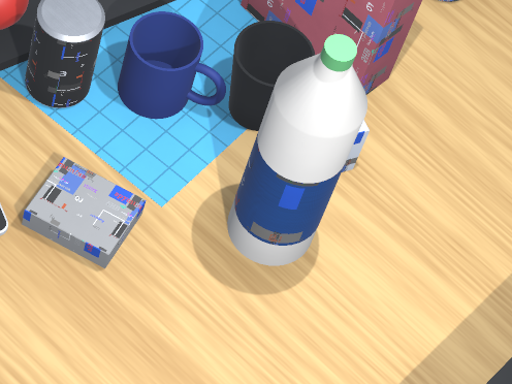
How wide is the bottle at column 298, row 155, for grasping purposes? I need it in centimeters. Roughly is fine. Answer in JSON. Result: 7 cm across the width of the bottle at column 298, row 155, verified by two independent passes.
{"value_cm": 7}

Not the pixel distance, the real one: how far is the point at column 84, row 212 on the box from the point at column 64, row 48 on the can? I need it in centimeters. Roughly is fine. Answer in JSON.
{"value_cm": 13}

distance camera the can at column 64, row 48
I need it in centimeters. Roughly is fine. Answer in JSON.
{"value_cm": 148}

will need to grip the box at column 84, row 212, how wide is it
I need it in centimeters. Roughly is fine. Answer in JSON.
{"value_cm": 8}

